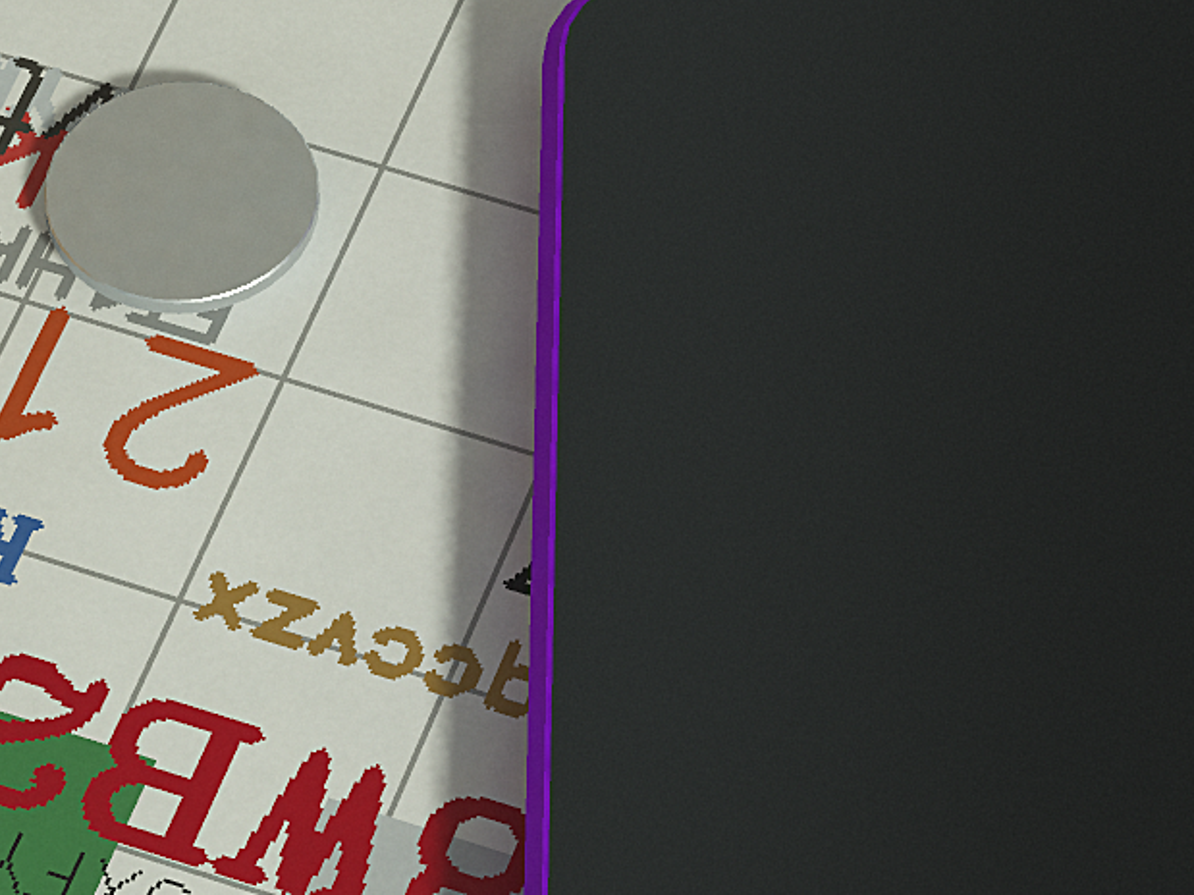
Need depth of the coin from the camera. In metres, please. approx. 0.63 m
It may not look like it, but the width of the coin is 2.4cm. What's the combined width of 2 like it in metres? 0.048 m
